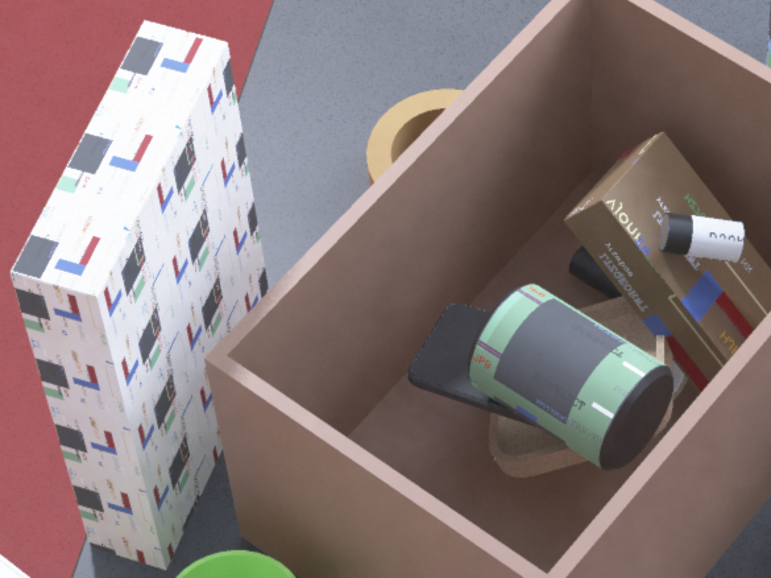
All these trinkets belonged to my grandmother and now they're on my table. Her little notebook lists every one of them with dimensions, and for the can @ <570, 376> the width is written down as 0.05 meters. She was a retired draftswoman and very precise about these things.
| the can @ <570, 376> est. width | 0.05 meters |
